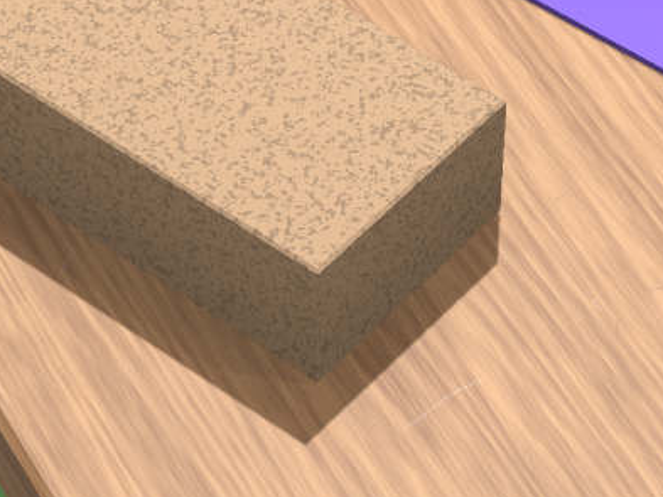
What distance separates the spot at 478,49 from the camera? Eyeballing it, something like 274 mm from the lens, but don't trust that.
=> 890 mm
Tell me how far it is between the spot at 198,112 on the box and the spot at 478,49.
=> 92 mm
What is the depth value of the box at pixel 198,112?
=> 825 mm
